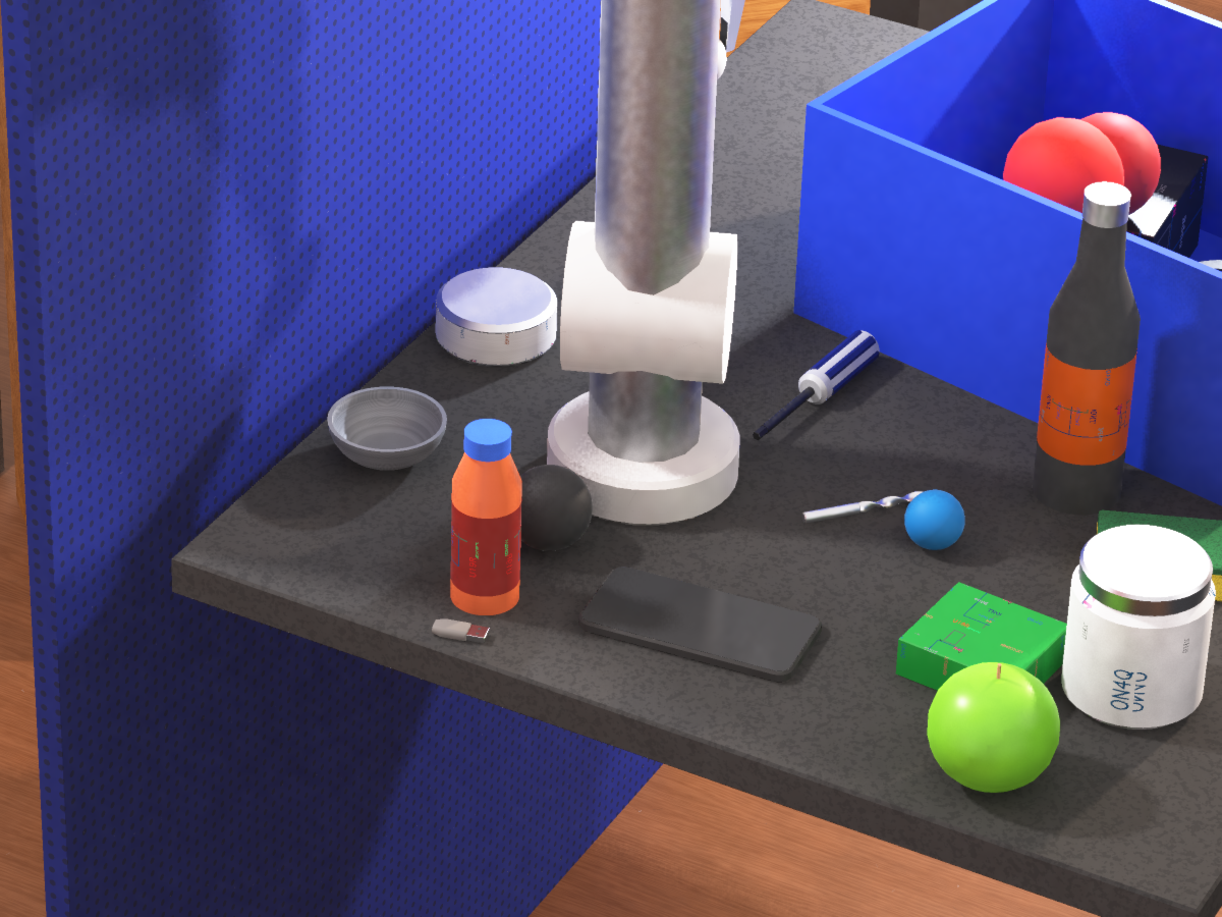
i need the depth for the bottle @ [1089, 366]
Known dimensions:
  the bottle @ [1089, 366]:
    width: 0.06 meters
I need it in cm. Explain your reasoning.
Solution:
True size ≈ 6.0 cm (as stated)
Opposite edges: (1046, 343), (1136, 353)
Size in pixels = √((1136 − 1046)² + (353 − 343)²) = 91 px
Focal length ≈ 4540 px
Distance = focal length × true size / size in pixels = 4540 × 6.0 / 91 = 299.3 cm
